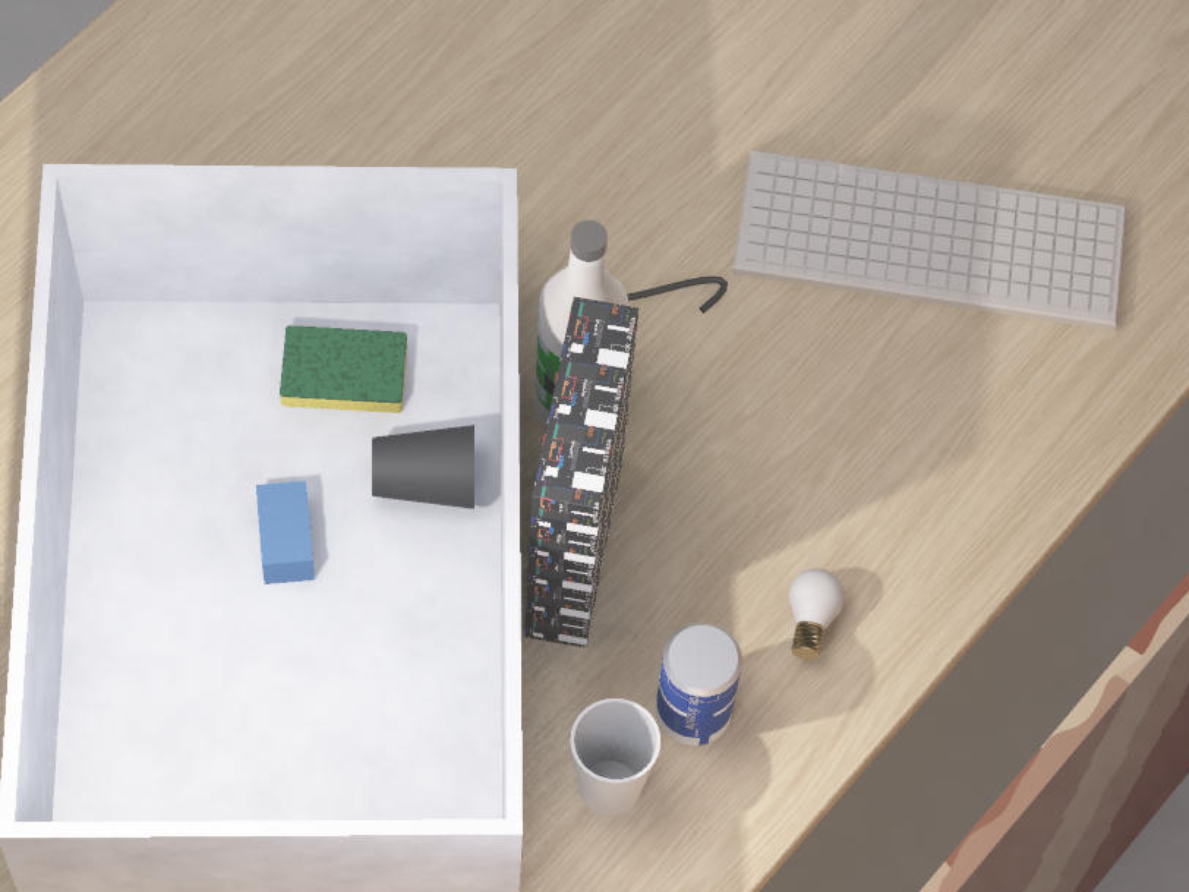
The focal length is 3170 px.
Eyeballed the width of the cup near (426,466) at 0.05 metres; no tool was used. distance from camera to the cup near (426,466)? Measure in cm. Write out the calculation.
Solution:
Real span ≈ 6.1 cm
Edges: (423, 431), (423, 501)
Span in pixels = 501 - 431 = 70 px
Depth = focal length · real span / span in pixels = 3170 · 6.1 / 70 = 276.2 cm
